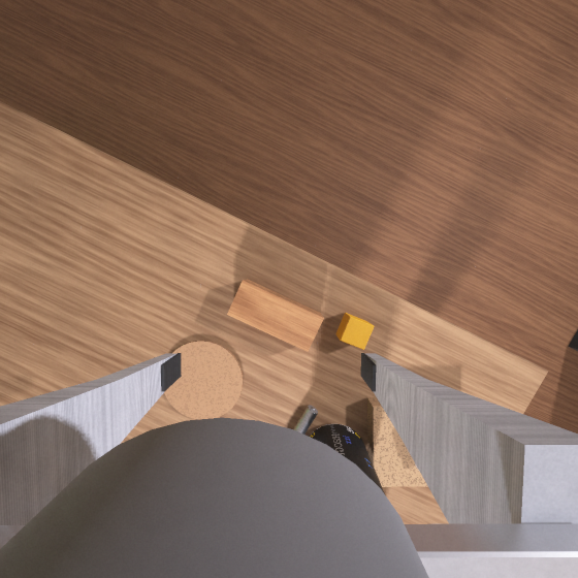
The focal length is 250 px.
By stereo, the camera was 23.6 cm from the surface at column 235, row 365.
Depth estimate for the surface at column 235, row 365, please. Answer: 23.6 cm
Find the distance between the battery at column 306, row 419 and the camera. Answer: 23 cm
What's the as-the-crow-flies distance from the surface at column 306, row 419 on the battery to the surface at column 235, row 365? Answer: 8.1 cm
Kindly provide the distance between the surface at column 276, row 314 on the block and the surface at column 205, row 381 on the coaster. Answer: 9.8 cm
